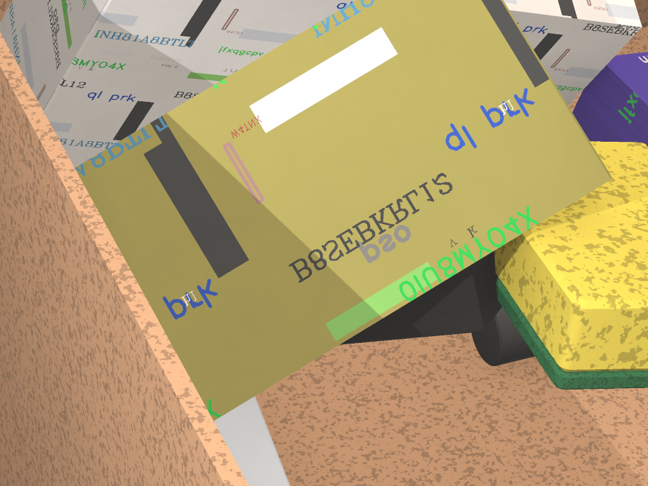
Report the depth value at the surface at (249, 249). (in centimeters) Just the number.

65.3

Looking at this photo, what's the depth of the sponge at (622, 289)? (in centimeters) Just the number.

63.9

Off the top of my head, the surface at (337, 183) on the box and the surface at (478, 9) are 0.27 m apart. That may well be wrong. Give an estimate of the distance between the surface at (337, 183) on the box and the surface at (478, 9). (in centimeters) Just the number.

7.2

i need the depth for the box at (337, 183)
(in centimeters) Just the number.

65.6

